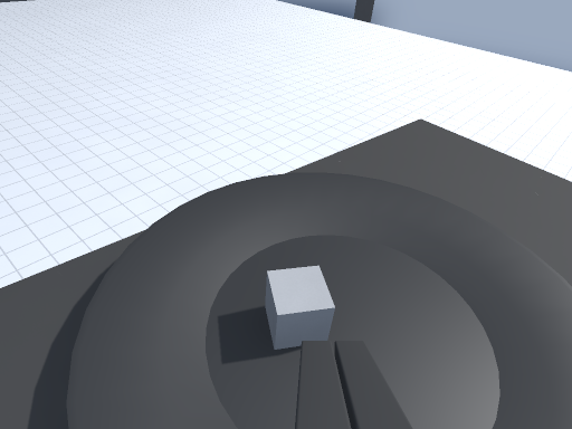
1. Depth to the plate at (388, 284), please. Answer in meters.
About 0.216 m
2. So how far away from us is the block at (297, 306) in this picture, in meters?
About 0.166 m
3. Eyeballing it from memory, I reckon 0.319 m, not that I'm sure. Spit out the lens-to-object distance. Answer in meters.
About 0.166 m
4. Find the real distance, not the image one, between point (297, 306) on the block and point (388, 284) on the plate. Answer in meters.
About 0.072 m
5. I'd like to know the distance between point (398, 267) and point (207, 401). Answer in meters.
About 0.13 m
